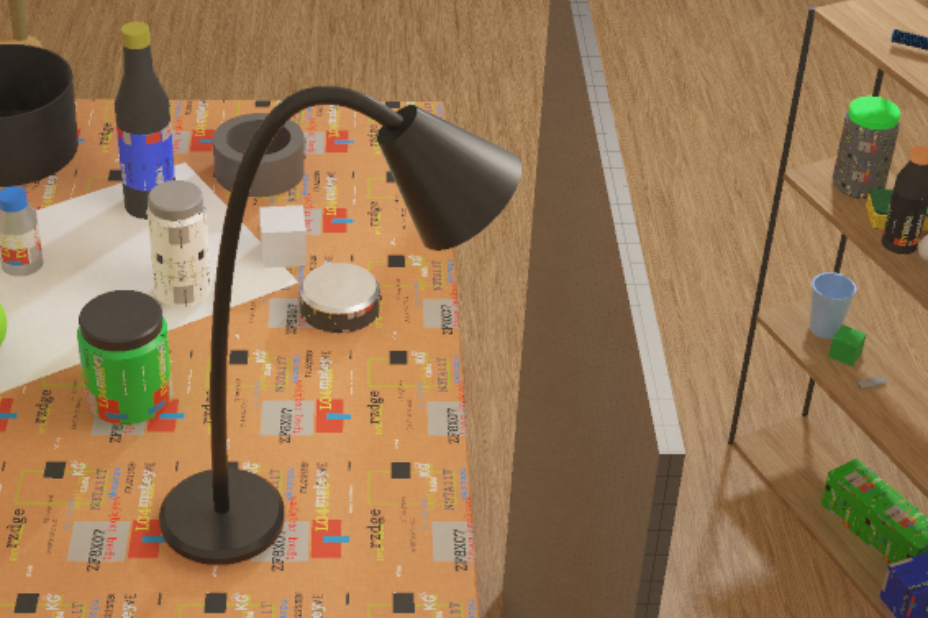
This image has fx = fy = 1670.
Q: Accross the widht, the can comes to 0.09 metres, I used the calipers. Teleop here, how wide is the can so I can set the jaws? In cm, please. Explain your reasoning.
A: Actual size = 9.0 cm (your figure)
So the width is 9.0 cm.
